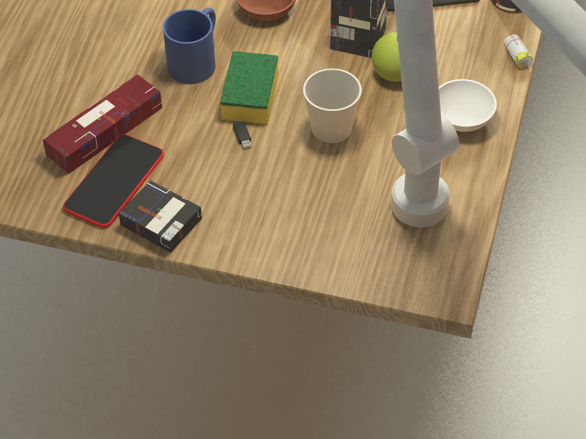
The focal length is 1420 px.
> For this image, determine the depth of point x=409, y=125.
1.85 m
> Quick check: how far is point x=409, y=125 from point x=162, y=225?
0.37 m
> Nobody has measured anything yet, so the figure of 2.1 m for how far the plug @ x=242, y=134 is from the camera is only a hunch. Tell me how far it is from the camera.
2.07 m
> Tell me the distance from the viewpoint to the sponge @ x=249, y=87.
2.08 m
